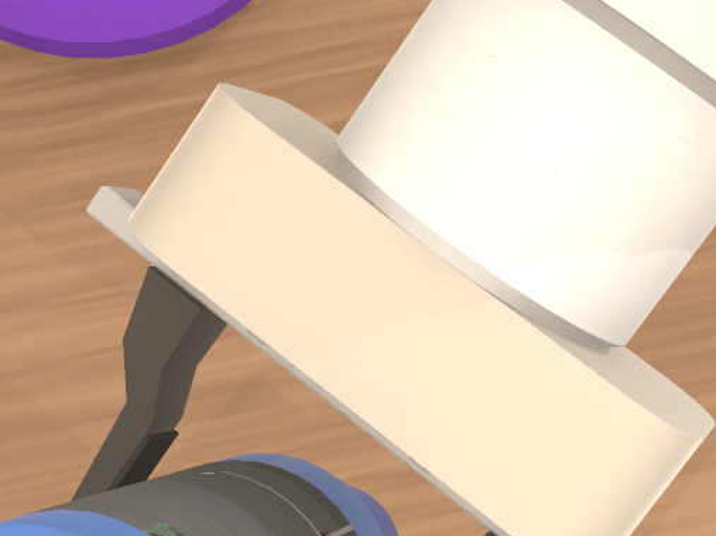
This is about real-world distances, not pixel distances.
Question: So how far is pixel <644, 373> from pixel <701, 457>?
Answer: 14.8 centimetres

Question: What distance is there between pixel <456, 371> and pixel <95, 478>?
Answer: 7.5 centimetres

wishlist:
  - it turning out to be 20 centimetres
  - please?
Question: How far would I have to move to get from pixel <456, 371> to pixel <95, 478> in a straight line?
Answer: 7.5 centimetres

